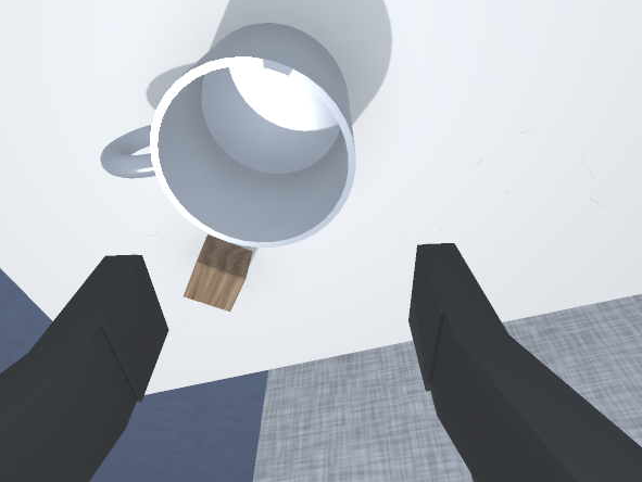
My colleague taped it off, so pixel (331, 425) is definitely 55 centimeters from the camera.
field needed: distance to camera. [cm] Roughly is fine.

55

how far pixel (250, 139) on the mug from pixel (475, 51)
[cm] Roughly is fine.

11

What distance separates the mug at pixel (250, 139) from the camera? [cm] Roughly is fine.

21

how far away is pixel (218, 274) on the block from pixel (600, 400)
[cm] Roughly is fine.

47

